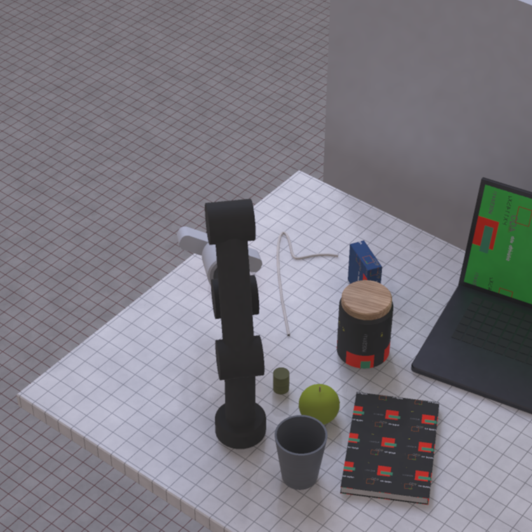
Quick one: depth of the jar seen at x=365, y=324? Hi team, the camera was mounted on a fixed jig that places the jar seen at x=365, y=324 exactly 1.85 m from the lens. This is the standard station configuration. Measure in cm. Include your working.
Depth = 185.0 cm (from the question)
There's nothing to calculate: the depth is 185.0 cm.
